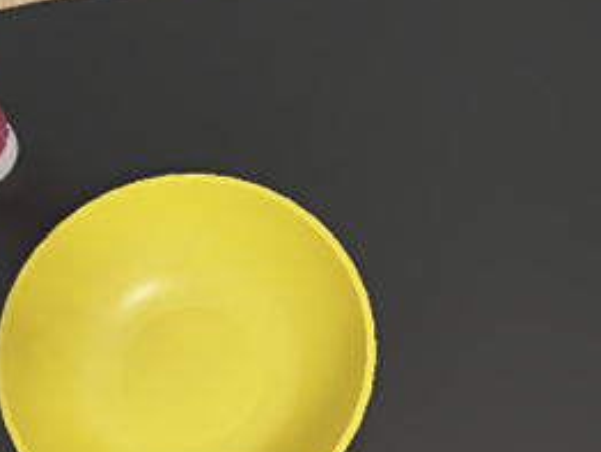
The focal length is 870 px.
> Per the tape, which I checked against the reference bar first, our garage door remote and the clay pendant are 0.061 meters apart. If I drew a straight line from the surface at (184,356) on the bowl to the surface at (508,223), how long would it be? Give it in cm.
16.3
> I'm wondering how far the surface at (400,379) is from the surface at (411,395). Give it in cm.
0.9
